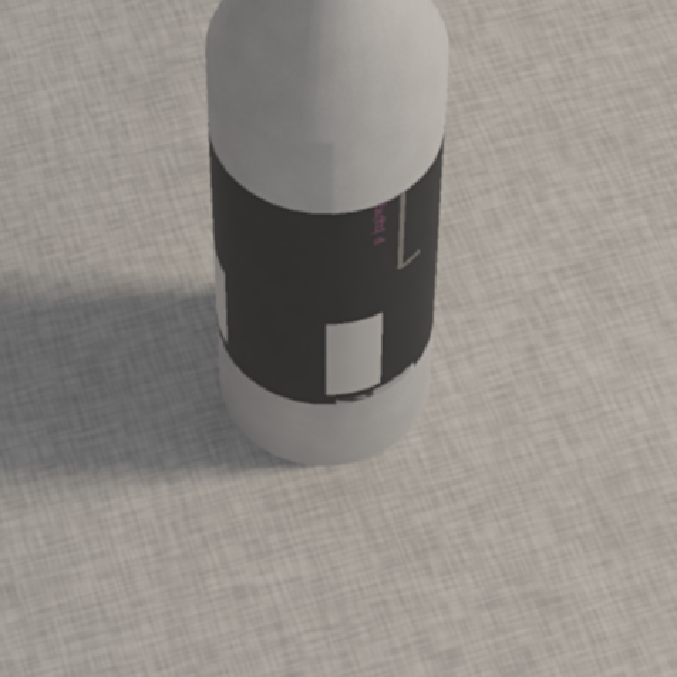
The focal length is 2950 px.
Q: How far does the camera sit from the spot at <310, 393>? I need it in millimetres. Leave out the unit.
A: 1008
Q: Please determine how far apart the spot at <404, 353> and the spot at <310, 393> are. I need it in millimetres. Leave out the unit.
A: 35
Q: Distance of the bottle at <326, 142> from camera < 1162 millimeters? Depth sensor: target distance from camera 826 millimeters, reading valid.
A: Yes.
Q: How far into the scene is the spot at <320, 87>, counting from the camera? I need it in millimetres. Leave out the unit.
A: 817
